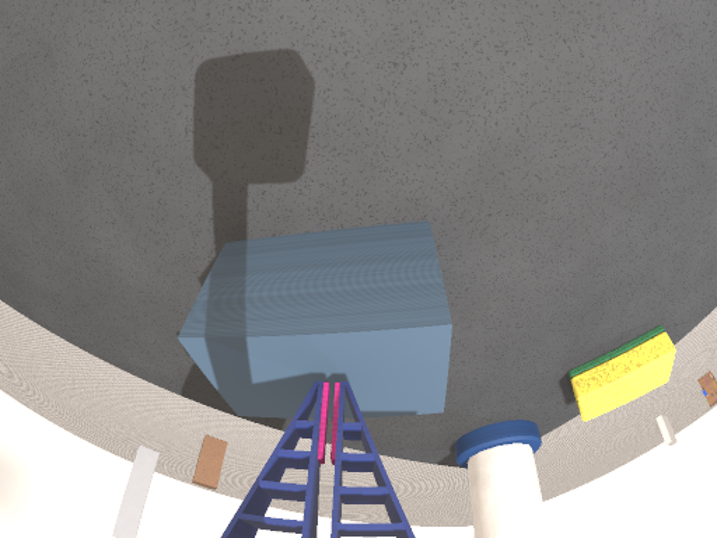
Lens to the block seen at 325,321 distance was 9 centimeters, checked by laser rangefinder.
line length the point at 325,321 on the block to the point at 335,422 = 3 centimeters.
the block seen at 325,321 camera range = 9 centimeters.
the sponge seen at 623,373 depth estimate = 15 centimeters.
